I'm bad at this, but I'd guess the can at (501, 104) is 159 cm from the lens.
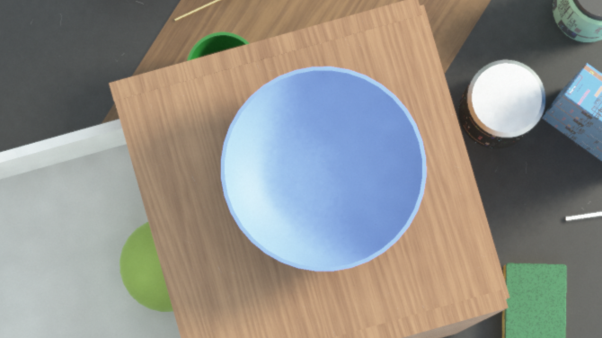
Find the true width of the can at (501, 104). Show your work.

Distance from the camera ~ 263.8 cm
Edge pixels: (474, 77), (528, 131)
Span in the image = sqrt((528 - 474)**2 + (131 - 77)**2) = 76 px
Focal length ~ 2790 px
Actual span = distance from the camera * span in the image / focal length = 263.8 * 76 / 2790 = 7.2 cm
